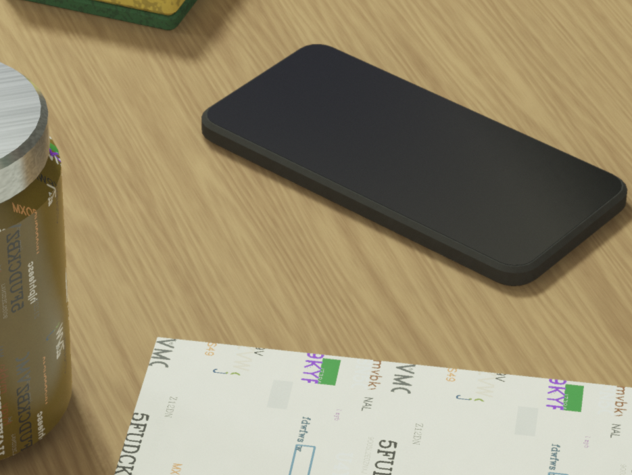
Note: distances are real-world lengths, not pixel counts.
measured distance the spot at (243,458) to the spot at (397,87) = 196mm
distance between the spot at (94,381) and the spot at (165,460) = 44mm
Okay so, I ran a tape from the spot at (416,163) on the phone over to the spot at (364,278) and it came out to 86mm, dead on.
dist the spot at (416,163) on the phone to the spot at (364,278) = 86mm
